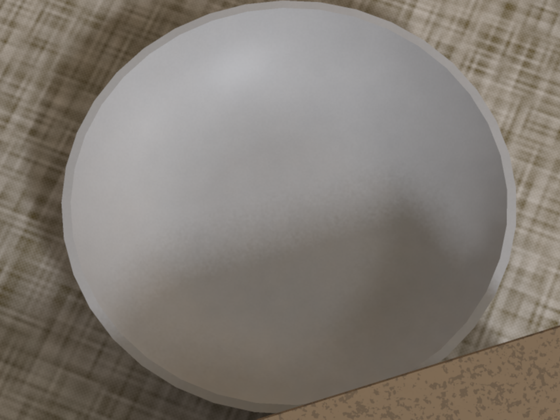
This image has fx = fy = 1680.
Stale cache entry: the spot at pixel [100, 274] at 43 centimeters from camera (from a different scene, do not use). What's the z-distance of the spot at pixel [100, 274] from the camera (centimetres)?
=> About 55.2 cm
